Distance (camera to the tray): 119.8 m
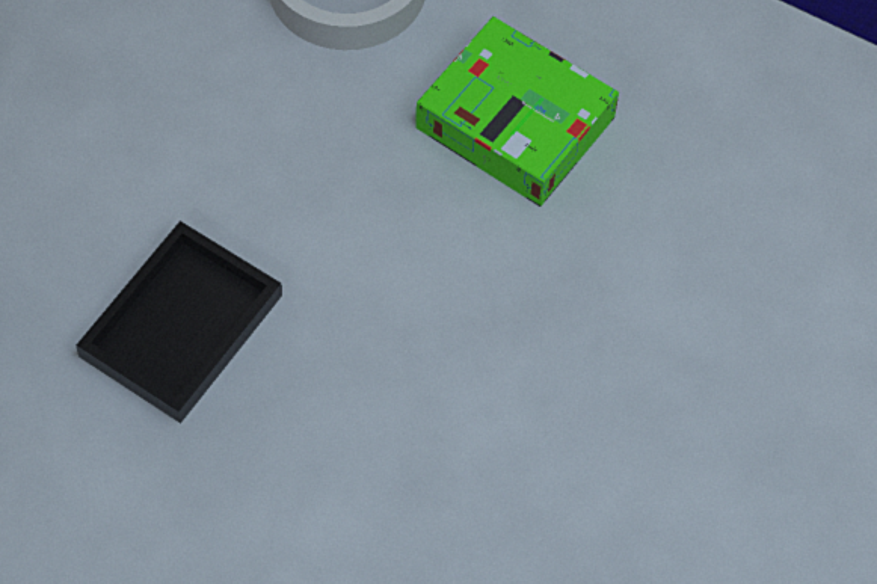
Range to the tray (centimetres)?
That 119.8 m doesn't fit this picture. I'd estimate 119.8 centimeters.

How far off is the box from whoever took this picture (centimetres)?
123 centimeters

